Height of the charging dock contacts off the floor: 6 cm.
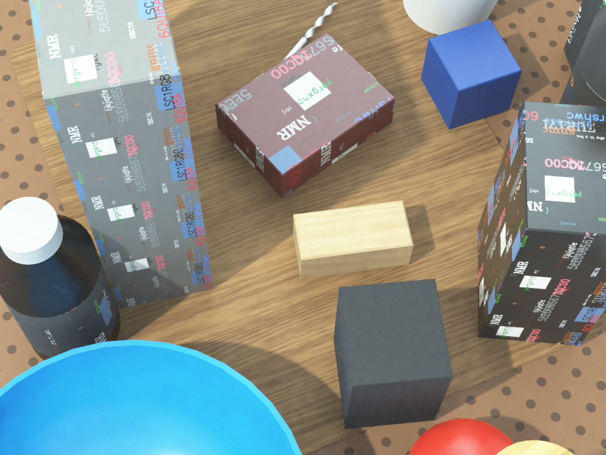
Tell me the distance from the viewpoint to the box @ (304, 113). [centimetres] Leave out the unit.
62.8
